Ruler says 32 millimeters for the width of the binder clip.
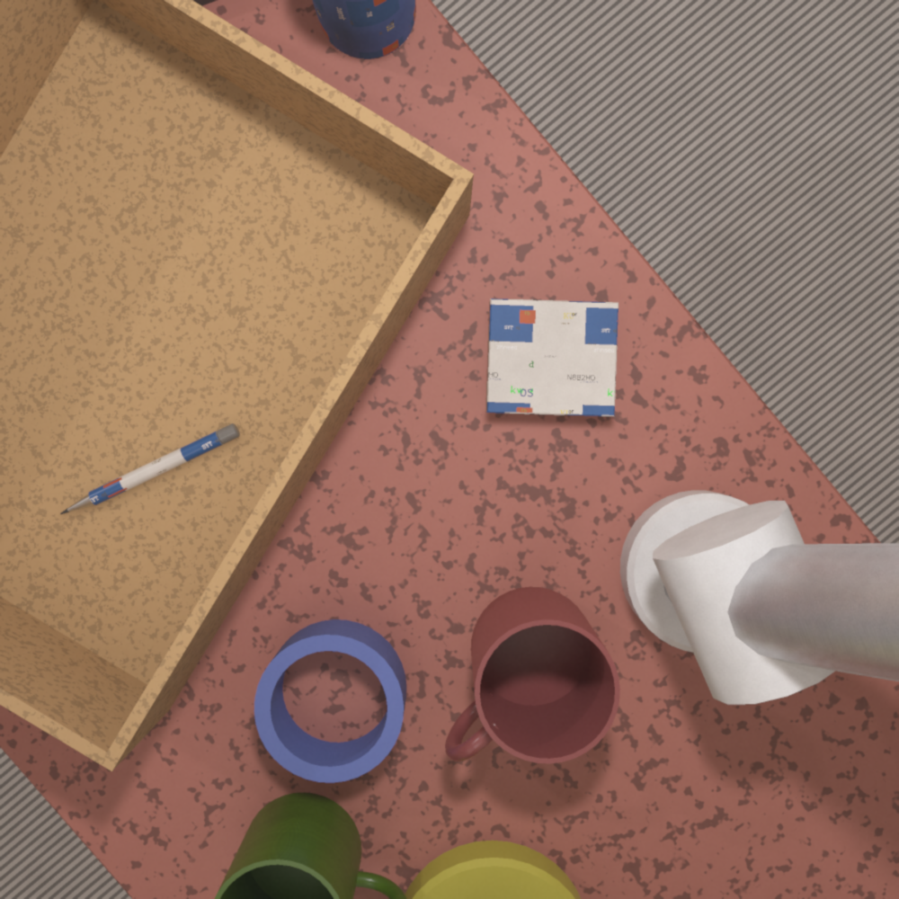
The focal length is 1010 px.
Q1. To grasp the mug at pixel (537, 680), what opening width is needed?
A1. 88 millimeters

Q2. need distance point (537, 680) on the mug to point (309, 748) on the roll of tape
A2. 161 millimeters

